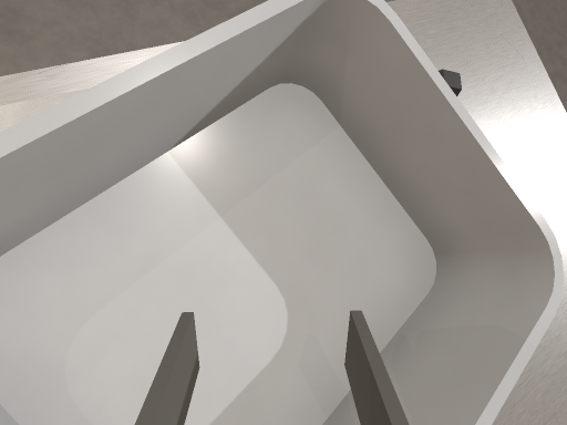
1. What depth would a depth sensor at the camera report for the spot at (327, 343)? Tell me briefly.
The spot at (327, 343) sits about 22 cm away.
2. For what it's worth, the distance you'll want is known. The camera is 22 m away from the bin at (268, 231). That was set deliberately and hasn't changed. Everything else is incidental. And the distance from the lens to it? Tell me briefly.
Roughly 22 cm. The 22 m figure must have the wrong number or unit.
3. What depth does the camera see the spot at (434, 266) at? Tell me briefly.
The depth is 26 cm.
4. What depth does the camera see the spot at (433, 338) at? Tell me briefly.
The depth is 21 cm.
